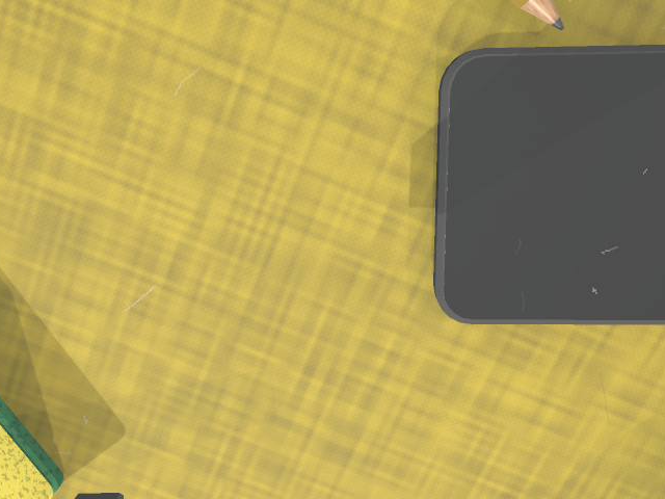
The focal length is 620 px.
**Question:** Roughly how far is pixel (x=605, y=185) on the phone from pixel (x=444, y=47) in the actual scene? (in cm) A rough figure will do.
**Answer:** 5 centimetres

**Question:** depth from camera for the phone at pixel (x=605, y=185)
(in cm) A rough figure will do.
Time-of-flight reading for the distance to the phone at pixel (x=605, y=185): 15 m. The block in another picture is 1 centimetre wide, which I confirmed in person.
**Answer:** 15 m can't be right. It looks like about 15 centimetres.

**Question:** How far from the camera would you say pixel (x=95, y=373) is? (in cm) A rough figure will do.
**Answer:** 18 centimetres

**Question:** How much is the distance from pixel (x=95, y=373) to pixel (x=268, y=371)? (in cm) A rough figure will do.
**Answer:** 5 centimetres

